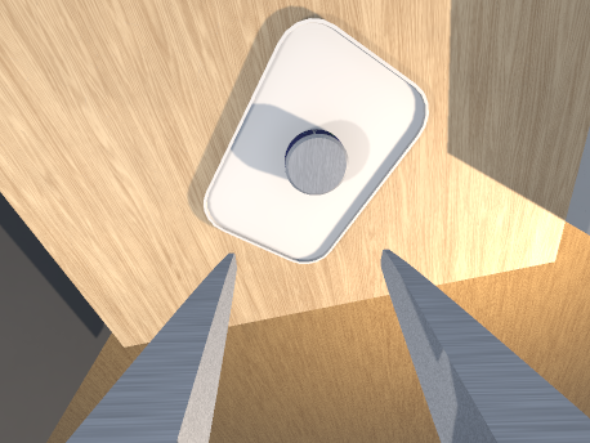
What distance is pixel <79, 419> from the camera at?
202.2 cm

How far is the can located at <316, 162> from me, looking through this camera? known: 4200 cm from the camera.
About 38.6 cm, going by the photo. Is 4200 cm a typo?

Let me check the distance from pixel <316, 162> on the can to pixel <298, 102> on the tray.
8.1 cm

